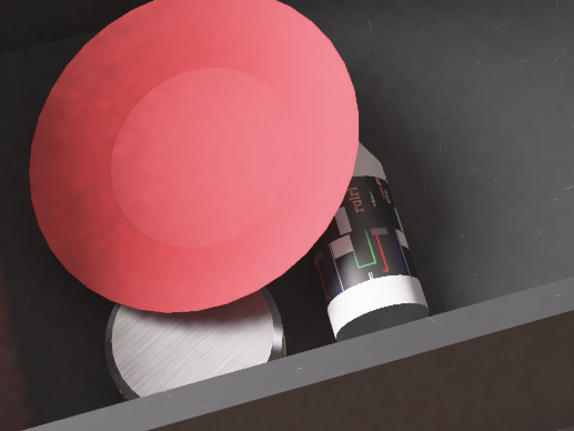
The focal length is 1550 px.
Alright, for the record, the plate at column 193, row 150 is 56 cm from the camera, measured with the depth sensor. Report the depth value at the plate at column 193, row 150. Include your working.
Distance from the camera ≈ 56.0 cm, as given
So the depth is 56.0 cm.
